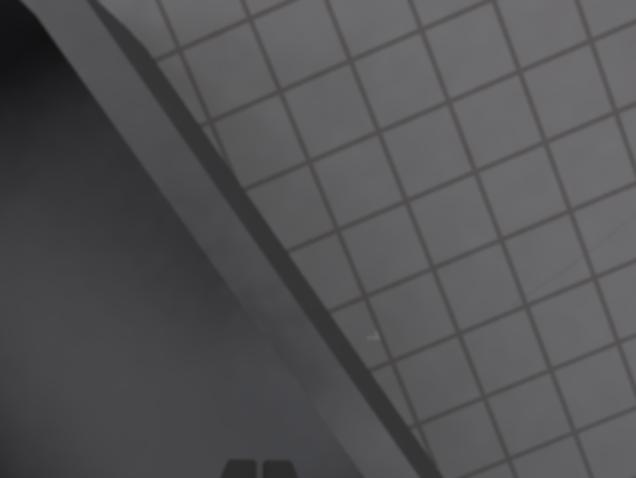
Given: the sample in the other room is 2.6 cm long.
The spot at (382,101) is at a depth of 17 cm.
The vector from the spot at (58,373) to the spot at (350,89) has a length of 10 cm.
